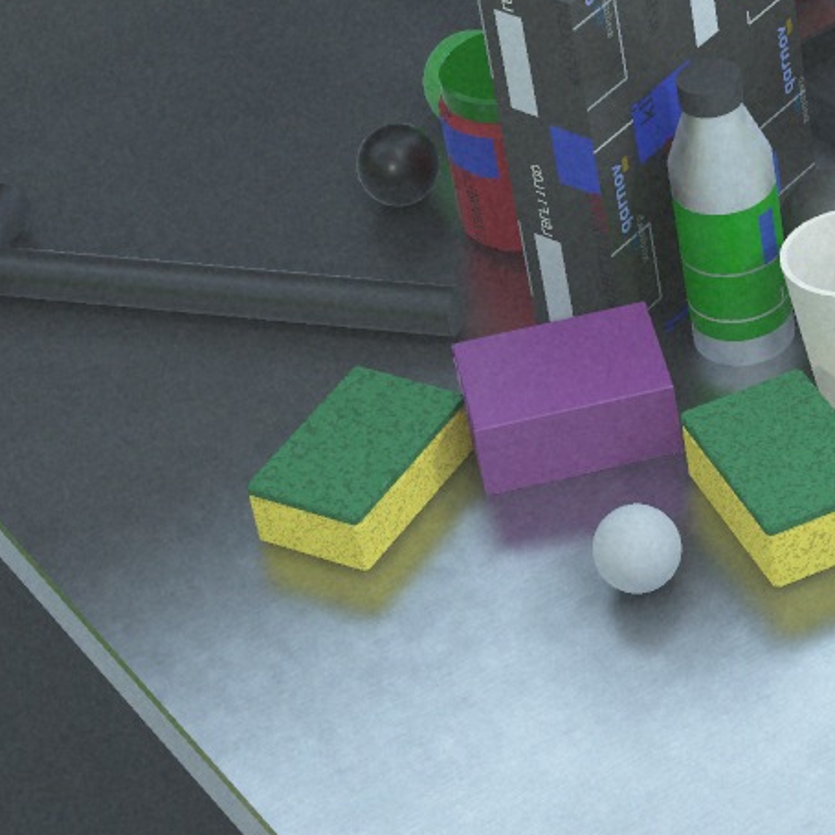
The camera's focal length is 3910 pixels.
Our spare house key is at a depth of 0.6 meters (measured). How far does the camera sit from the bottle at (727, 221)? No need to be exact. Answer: 1.8 meters
